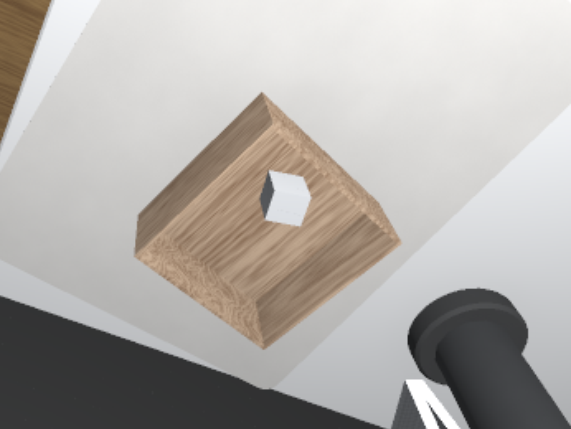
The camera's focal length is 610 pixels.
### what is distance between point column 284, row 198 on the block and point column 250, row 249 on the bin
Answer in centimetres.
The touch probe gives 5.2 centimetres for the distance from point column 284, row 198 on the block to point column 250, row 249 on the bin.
5.2 centimetres

